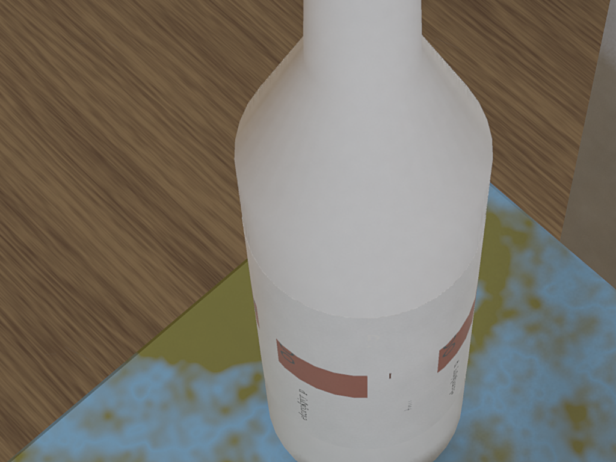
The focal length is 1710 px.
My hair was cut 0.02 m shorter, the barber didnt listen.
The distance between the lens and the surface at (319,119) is 0.46 m.
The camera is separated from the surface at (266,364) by 0.6 m.
